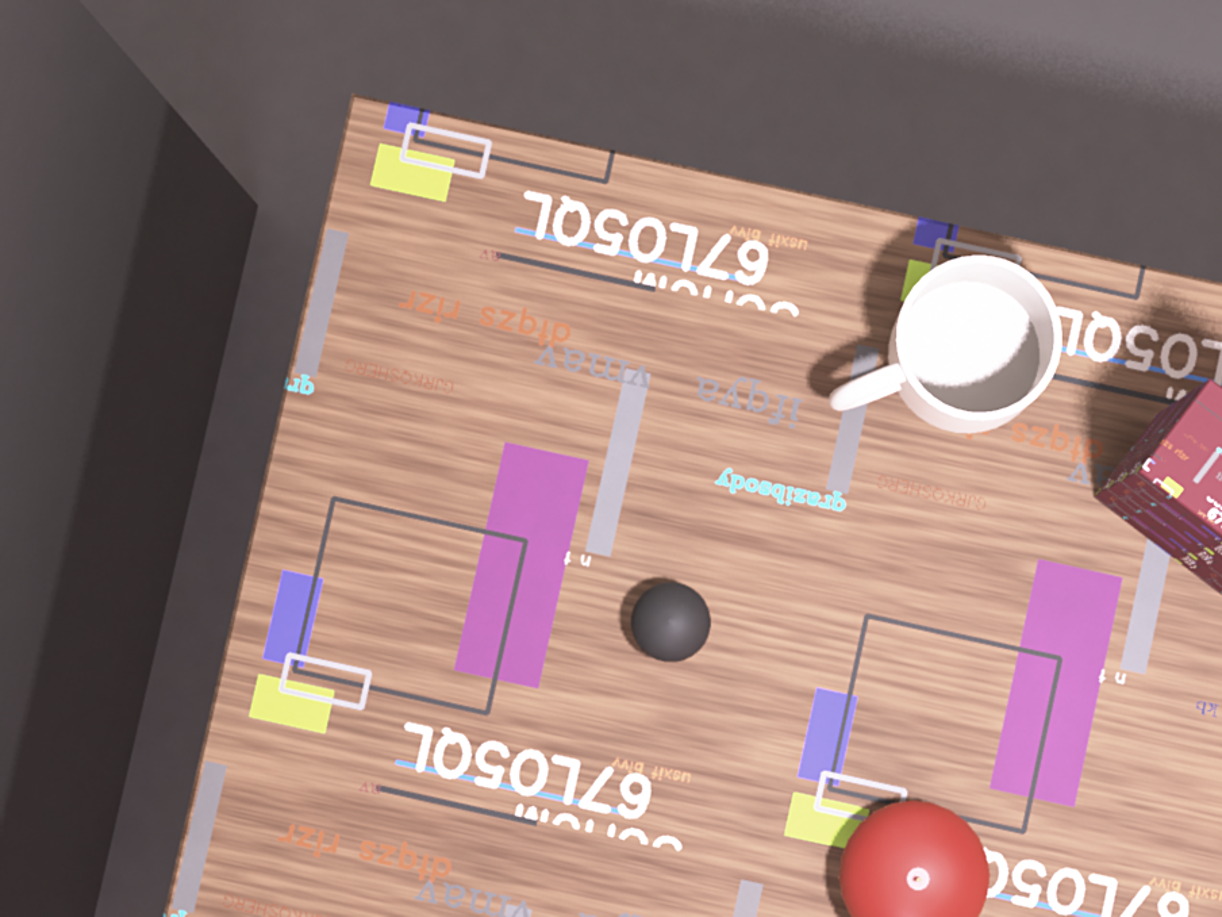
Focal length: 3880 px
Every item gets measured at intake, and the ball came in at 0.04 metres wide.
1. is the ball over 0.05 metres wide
No.
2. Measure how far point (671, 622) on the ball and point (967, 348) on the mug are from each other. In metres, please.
Around 0.21 metres.
